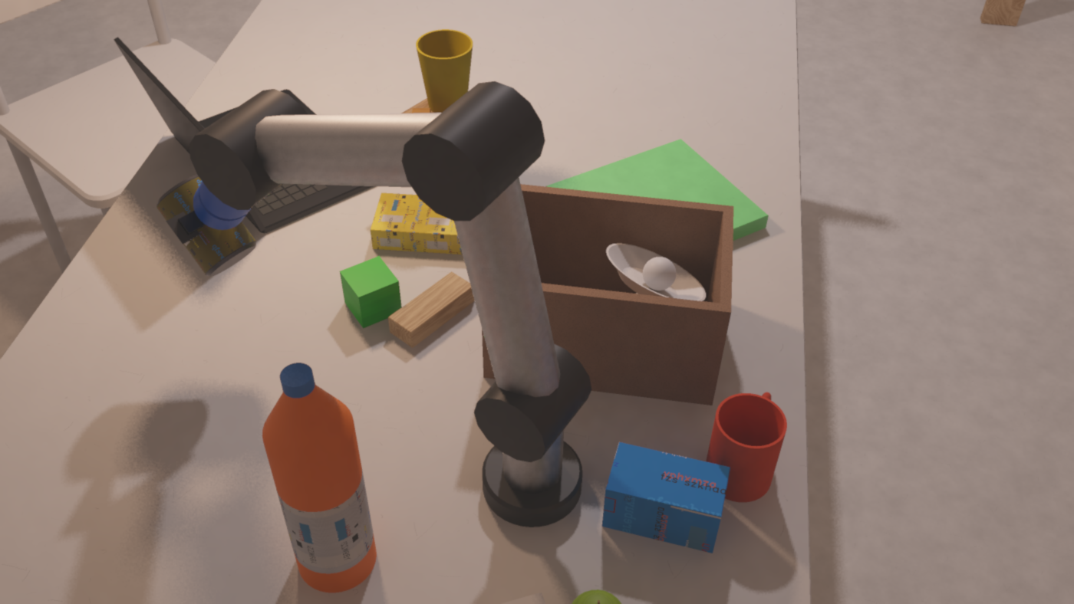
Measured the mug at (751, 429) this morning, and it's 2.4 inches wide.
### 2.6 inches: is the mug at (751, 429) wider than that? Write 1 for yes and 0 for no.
0

